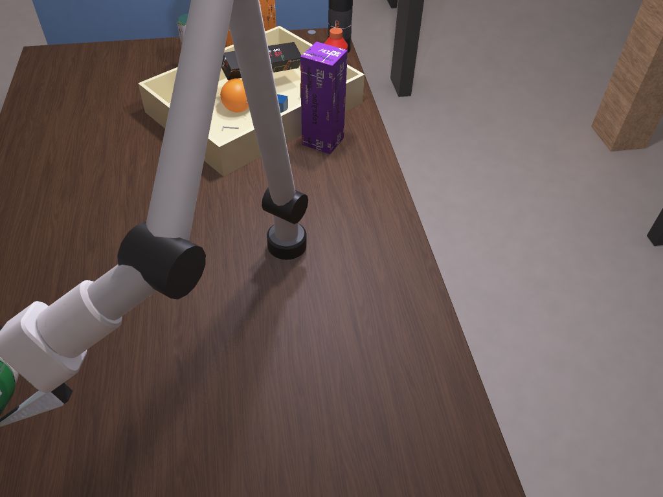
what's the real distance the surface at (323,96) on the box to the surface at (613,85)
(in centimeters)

Roughly 188 cm

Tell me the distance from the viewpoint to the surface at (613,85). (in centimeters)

Roughly 255.9 cm

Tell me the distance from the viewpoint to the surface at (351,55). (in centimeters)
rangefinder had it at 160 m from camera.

That 160 m doesn't fit this picture. I'd estimate 155.7 cm.

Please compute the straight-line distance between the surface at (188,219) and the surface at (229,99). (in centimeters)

Roughly 82.2 cm

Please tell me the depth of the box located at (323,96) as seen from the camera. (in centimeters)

Roughly 118.1 cm

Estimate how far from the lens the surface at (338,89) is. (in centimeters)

Roughly 119.2 cm

